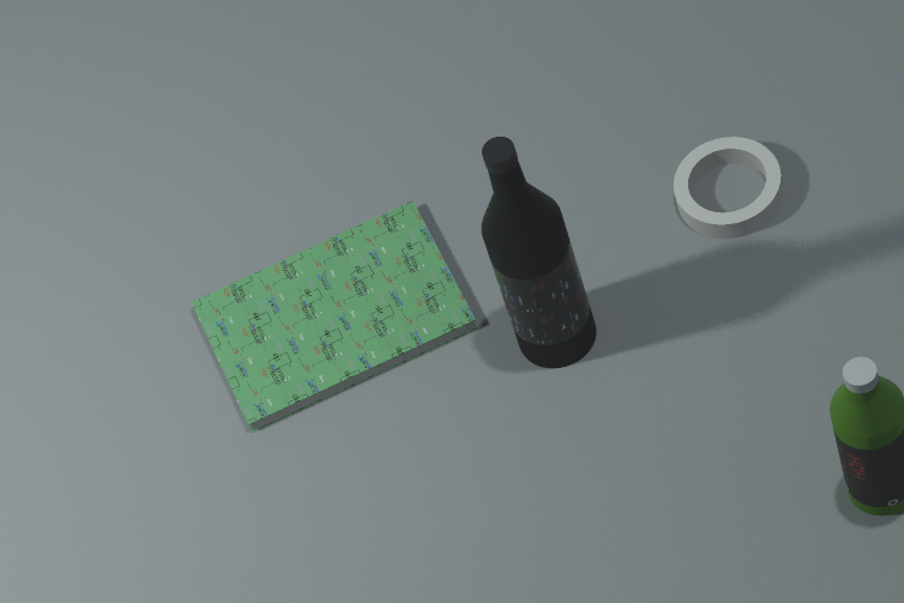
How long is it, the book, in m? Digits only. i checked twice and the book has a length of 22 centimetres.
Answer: 0.22
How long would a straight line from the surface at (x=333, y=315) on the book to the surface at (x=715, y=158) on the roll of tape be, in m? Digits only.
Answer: 0.37
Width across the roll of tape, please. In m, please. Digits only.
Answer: 0.1
